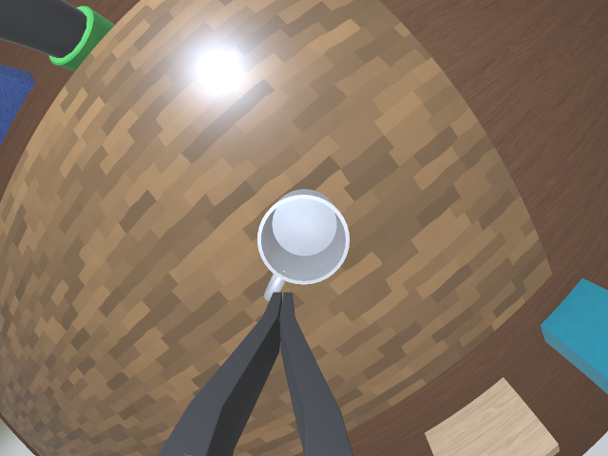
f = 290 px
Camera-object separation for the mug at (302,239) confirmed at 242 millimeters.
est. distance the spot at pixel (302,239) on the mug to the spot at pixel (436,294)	138 millimeters.
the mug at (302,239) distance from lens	242 millimeters.
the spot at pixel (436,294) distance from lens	254 millimeters.
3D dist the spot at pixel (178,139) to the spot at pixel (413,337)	288 millimeters.
